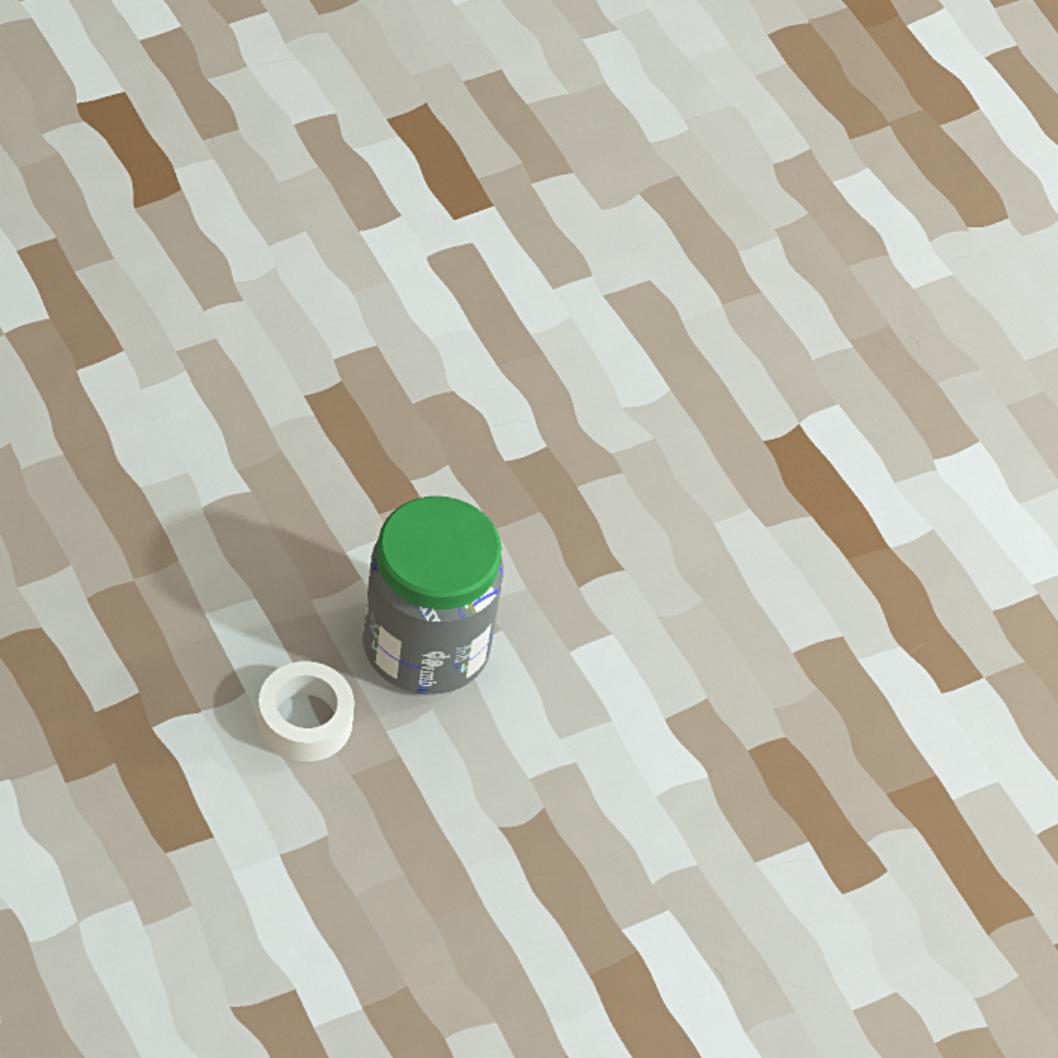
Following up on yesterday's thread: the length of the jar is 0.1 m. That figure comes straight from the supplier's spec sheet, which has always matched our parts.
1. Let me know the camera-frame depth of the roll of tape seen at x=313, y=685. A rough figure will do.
1.5 m
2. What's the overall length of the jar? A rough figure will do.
0.1 m
